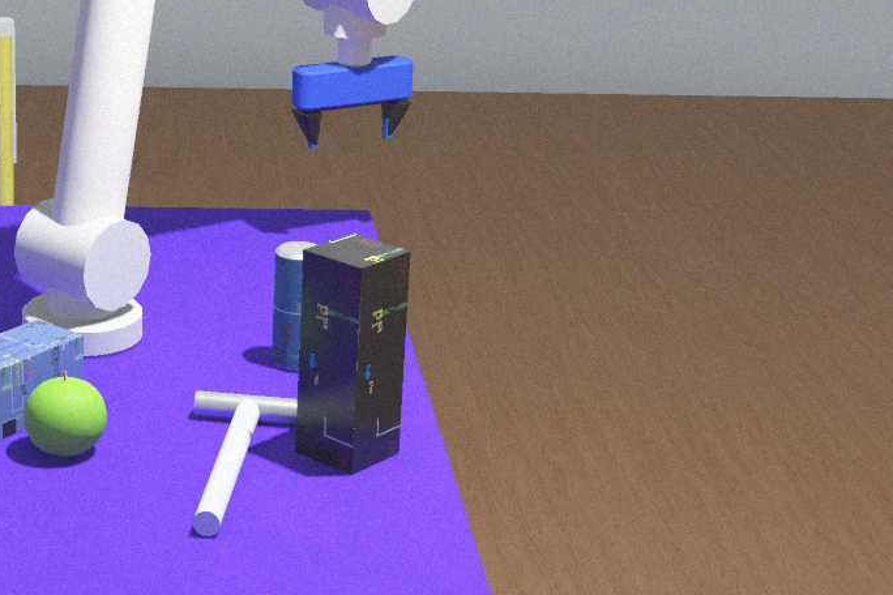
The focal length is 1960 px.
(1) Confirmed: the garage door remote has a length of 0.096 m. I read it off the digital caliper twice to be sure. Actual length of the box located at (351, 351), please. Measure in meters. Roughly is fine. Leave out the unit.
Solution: 0.2
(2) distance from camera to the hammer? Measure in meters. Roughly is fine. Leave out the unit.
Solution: 1.9
